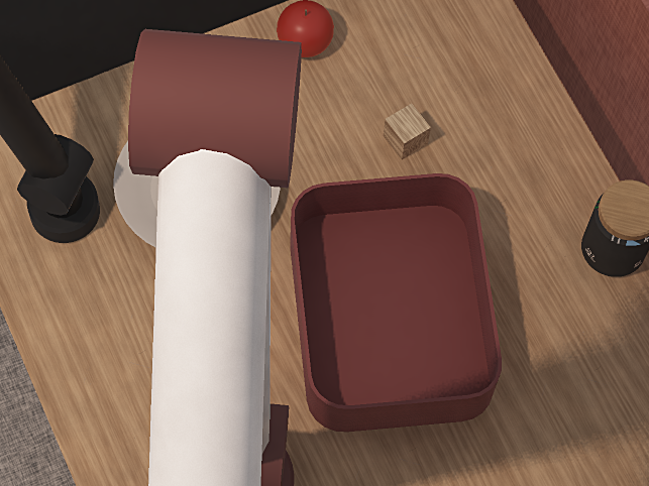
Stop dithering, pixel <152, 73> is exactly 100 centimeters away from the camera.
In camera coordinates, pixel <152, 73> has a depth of 100 centimeters.
